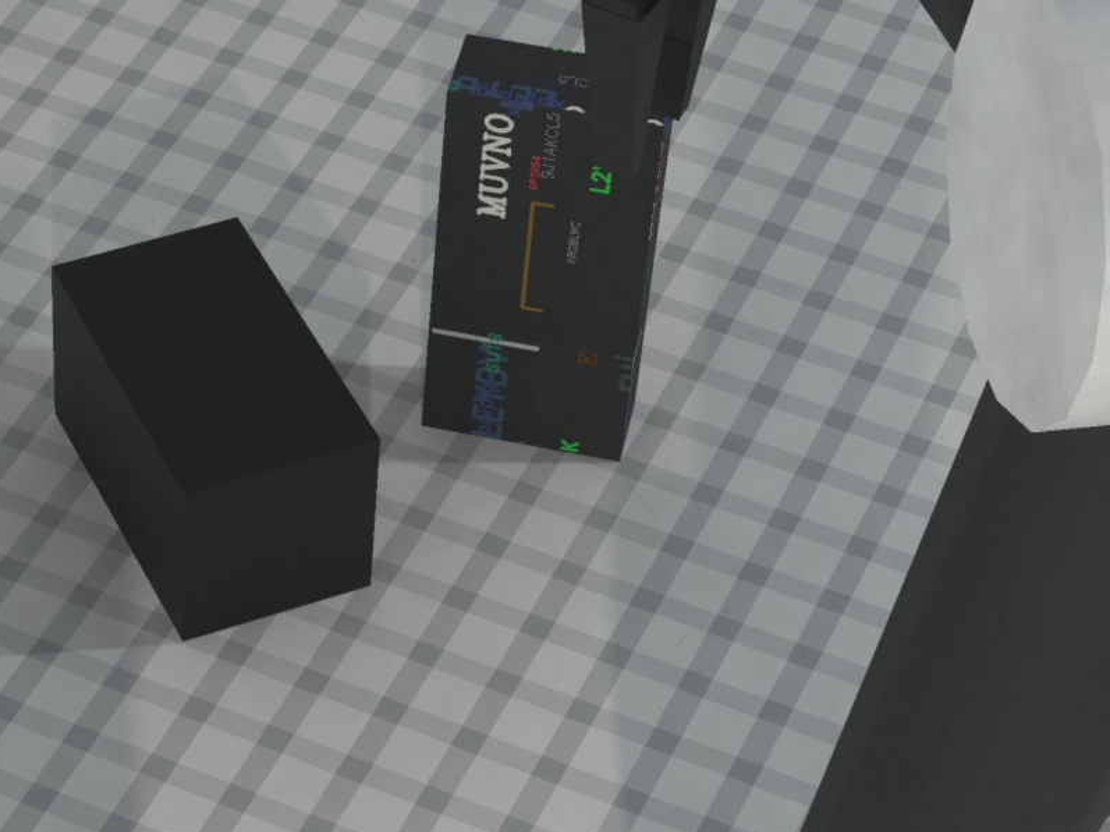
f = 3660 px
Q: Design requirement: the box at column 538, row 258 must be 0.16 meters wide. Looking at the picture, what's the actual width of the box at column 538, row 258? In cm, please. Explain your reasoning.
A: Distance ≈ 151.5 cm
Opposite edges: (436, 233), (651, 262)
Span in the image = √((651 − 436)² + (262 − 233)²) = 217 px
True span = distance × span in the image / focal length = 151.5 × 217 / 3660 = 9.0 cm
